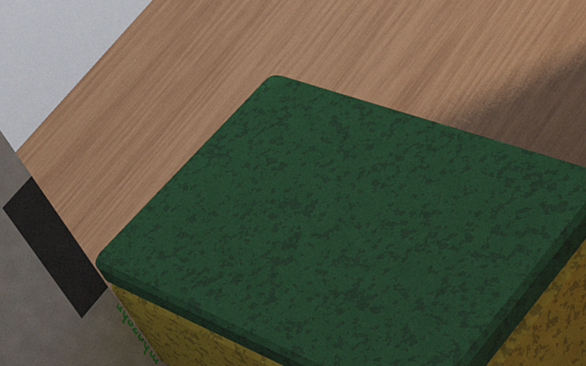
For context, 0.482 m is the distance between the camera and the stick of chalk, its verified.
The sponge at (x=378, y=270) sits 0.277 m from the camera.
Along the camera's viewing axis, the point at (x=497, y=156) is 0.286 m out.
